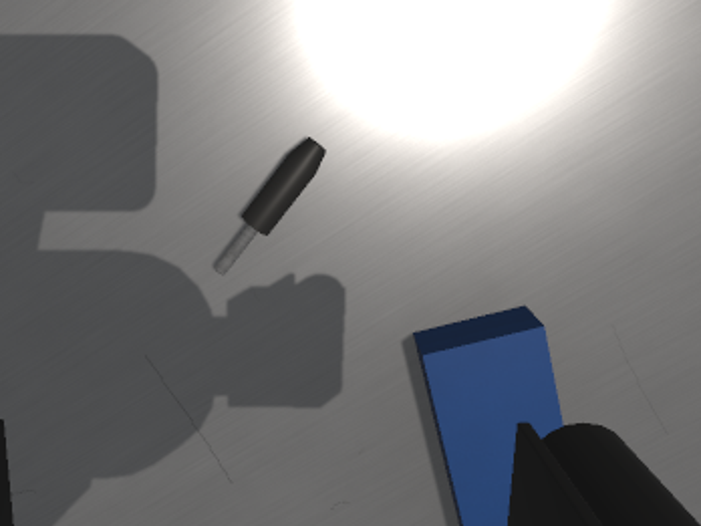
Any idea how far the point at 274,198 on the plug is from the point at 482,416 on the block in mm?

88 millimeters

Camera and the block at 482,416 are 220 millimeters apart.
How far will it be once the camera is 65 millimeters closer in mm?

155 millimeters

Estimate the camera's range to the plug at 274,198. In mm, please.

205 millimeters

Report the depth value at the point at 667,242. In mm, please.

228 millimeters

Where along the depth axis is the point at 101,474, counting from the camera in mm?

236 millimeters

